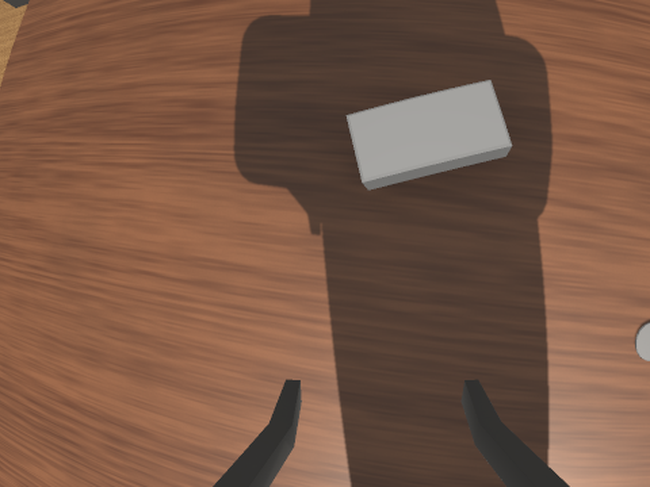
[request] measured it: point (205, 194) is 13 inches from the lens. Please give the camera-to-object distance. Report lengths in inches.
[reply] 13 inches
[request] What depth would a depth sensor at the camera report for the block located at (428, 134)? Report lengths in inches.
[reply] approximately 10.3 inches
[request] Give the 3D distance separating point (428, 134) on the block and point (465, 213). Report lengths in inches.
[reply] approximately 2.3 inches
